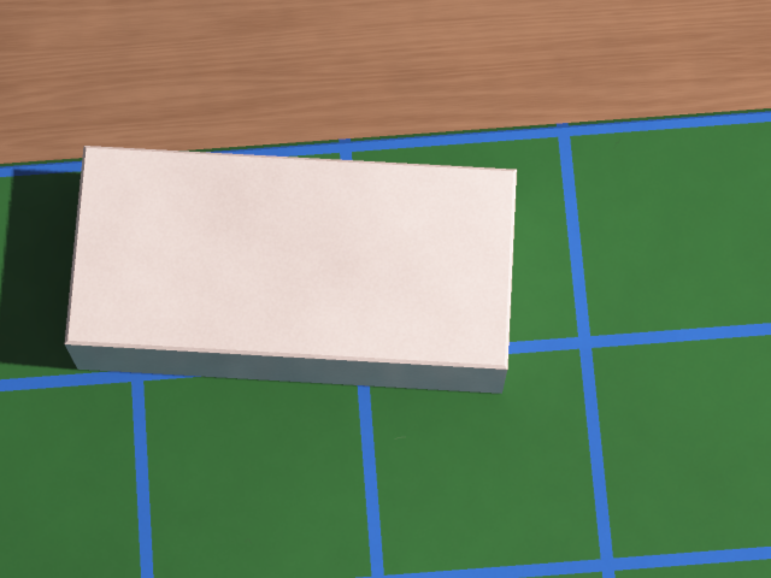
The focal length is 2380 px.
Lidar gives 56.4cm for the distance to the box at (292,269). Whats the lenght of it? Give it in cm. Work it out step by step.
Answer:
Depth = 56.4 cm, as given
Edge pixels: (73, 257), (511, 281)
Span in pixels = √((511 - 73)² + (281 - 257)²) = 439 px
True span = depth × span in pixels / focal length = 56.4 × 439 / 2380 = 10.4 cm
